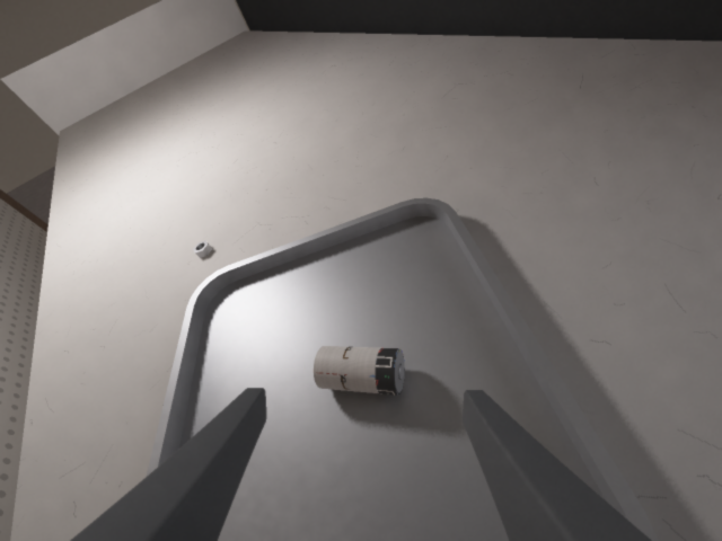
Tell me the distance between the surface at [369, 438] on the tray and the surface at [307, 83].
A string stretched from the surface at [369, 438] on the tray to the surface at [307, 83] would measure 632 mm.
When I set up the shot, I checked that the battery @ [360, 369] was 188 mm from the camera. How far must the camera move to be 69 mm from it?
It works out to 119 mm.
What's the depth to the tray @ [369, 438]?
The distance from the camera to the tray @ [369, 438] is 187 mm.
